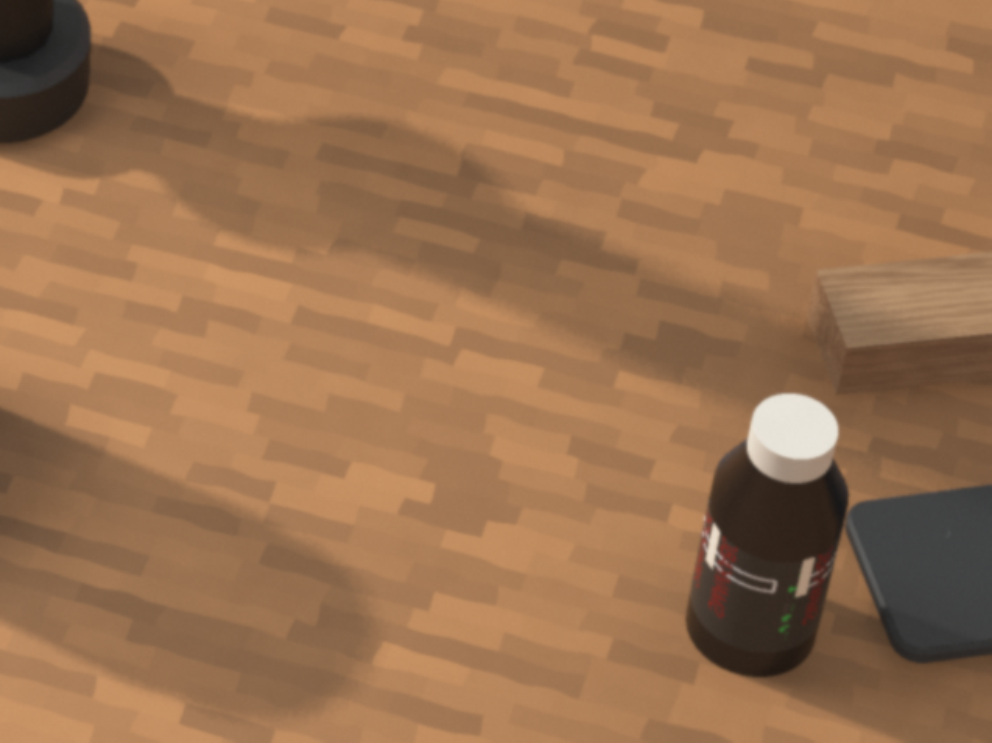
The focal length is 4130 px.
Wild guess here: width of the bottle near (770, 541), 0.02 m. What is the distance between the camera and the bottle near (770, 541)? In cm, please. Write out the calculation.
Physical size: about 4.8 cm
Endpoints: (703, 520), (837, 550)
Apparent size = sqrt((837 - 703)^2 + (550 - 520)^2) = 137 px
Depth = focal length * physical size / apparent size = 4130 * 4.8 / 137 = 144.7 cm
